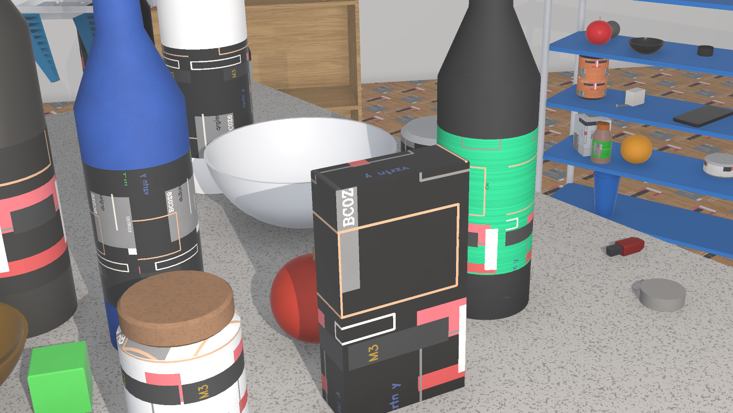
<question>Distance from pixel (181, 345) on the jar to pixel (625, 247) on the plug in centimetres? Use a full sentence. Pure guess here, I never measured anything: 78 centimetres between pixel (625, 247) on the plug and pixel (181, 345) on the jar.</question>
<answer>Measured in 3D, the distance from pixel (625, 247) on the plug to pixel (181, 345) on the jar is 45.4cm.</answer>
